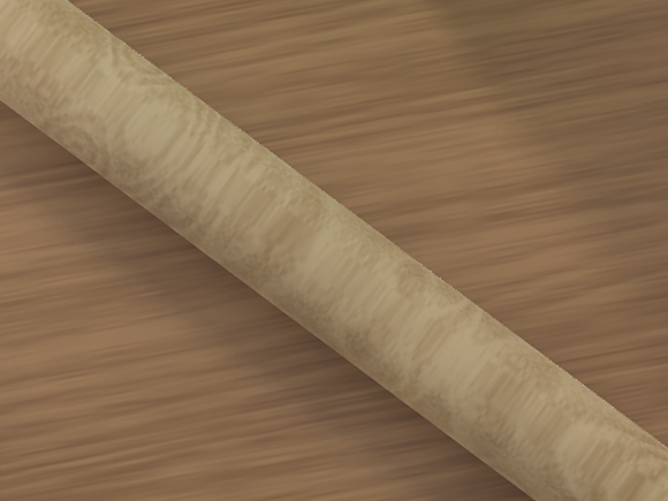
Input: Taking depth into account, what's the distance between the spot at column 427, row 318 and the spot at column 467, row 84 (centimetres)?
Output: 5.9 centimeters
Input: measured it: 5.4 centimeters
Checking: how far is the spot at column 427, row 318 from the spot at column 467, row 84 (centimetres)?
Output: 5.4 centimeters
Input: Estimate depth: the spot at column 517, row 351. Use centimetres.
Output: 65.6 centimeters
